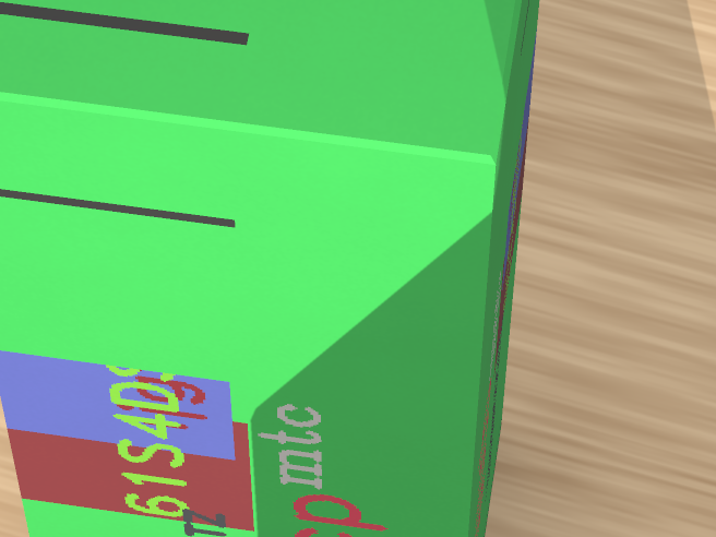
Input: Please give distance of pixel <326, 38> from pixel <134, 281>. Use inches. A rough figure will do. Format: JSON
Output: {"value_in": 2}
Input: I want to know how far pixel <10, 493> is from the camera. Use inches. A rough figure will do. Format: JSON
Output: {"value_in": 22}
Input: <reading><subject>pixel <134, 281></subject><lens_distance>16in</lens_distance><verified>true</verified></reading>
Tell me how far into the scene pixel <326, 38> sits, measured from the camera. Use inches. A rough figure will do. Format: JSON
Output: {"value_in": 15}
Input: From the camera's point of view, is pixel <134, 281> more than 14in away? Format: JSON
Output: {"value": true}
